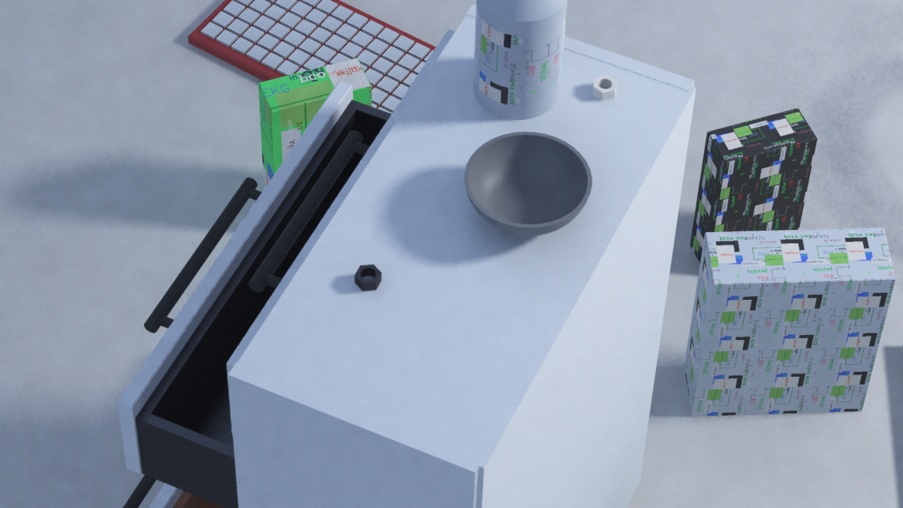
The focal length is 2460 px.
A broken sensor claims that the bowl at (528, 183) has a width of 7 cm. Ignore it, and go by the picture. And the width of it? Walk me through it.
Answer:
Distance ≈ 169.6 cm
Edge pixels: (465, 184), (591, 184)
Size in pixels = 591 - 465 = 126 px
Actual size = distance · size in pixels / focal length = 169.6 · 126 / 2460 = 8.7 cm
